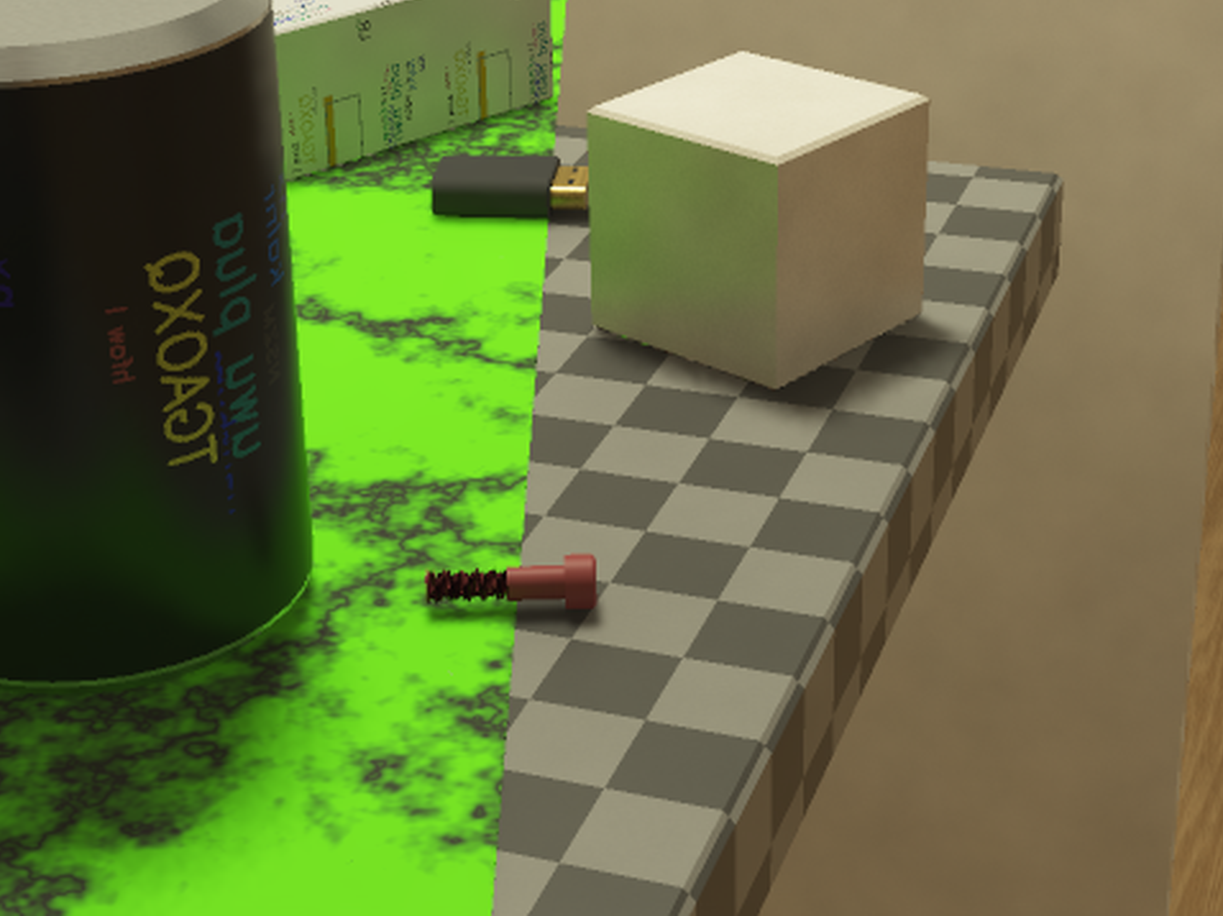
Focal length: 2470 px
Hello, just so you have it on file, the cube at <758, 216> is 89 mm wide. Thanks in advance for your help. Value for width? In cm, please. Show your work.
Real span = 8.9 cm (as stated)
There's nothing to calculate: the width is 8.9 cm.
